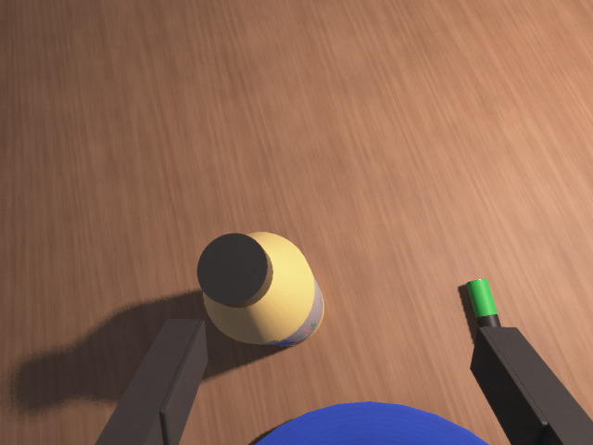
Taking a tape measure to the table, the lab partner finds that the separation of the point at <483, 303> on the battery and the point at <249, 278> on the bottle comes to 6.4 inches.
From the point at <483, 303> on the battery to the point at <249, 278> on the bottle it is 6.4 inches.
